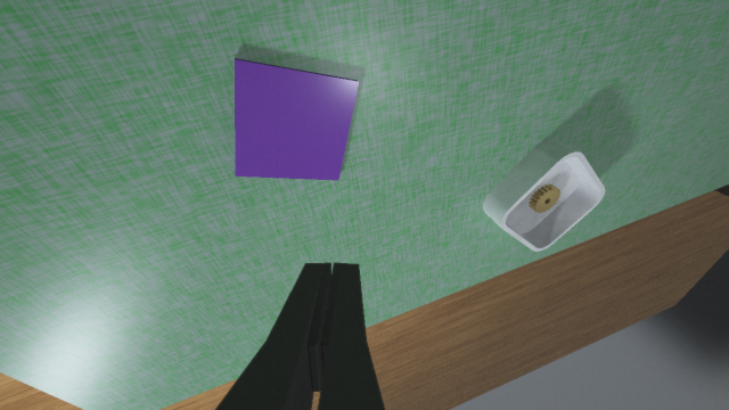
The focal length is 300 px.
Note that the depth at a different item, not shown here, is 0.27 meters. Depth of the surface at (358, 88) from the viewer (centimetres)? 27.7
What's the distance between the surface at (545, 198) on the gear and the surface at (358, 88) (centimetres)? 34
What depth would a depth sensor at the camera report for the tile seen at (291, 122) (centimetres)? 27
